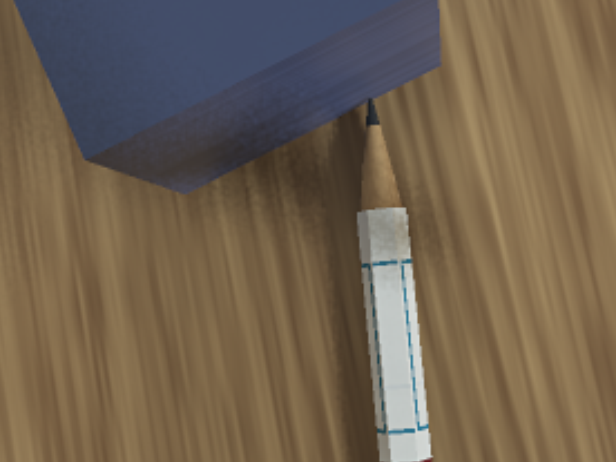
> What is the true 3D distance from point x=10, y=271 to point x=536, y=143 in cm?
7.9 centimeters.
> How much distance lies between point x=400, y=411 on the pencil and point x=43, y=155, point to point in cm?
6.5 centimeters.
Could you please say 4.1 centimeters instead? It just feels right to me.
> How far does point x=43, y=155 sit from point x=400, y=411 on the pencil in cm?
6.5 centimeters.
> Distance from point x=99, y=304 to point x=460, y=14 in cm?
6.8 centimeters.
